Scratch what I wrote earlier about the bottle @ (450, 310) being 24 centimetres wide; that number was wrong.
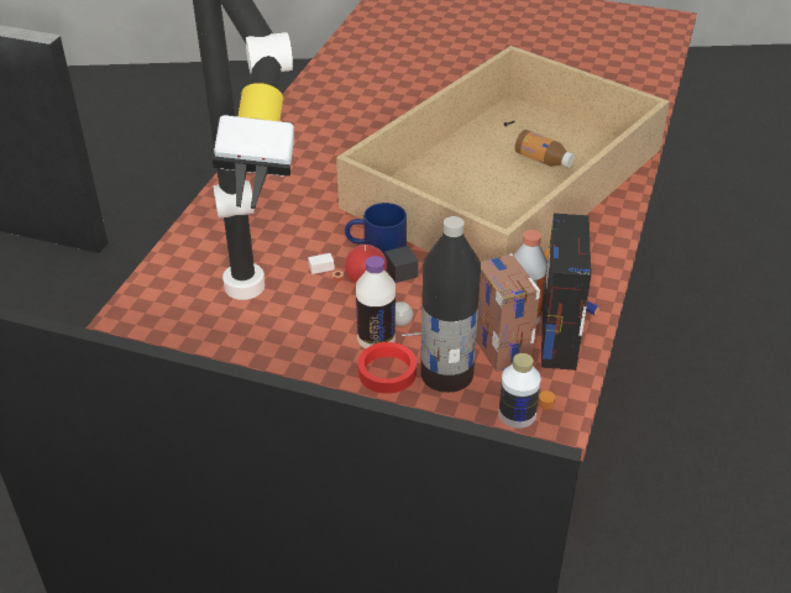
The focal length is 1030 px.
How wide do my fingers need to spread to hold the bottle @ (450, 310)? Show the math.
Distance ≈ 157.5 cm
Opposite edges: (422, 303), (477, 305)
Size in the image = √((477 - 422)² + (305 - 303)²) = 55 px
Physical size = distance × size in the image / focal length = 157.5 × 55 / 1030 = 8.4 cm
